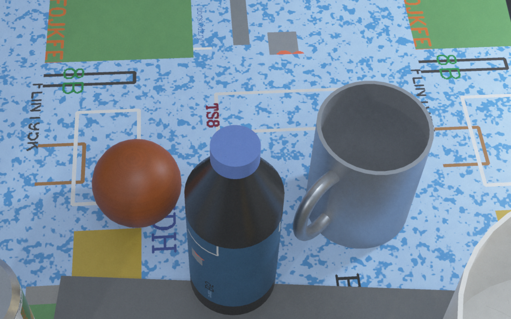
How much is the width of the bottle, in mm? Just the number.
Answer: 62
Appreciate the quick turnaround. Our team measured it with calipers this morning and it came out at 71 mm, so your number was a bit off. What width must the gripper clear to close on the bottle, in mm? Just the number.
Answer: 71
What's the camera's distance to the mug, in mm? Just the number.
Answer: 784
